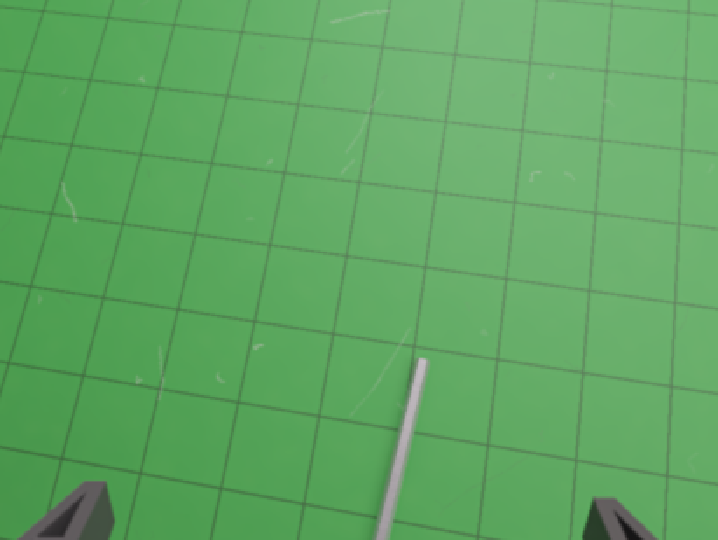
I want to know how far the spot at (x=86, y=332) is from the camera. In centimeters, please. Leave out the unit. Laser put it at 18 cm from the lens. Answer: 18
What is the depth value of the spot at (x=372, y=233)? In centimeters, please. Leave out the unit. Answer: 18.2
